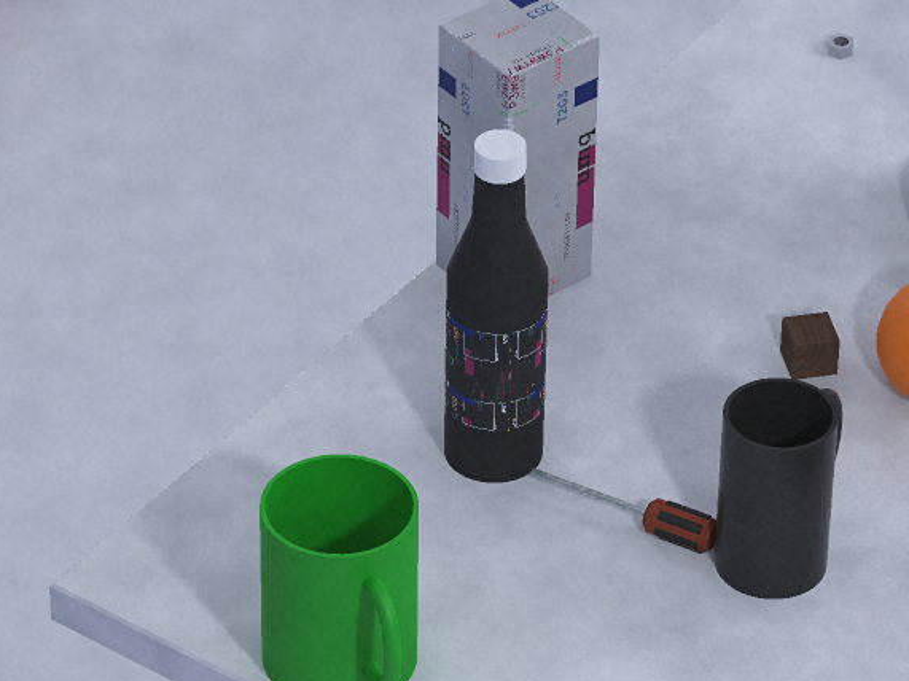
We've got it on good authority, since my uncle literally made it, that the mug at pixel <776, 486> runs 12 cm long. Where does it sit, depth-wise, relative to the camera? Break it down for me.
Actual span = 12.0 cm, as given
Opposite edges: (767, 599), (785, 380)
Span in pixels = sqrt((785 - 767)**2 + (599 - 380)**2) = 220 px
Focal length ~ 5310 px
Depth = focal length * actual span / span in pixels = 5310 * 12.0 / 220 = 289.6 cm
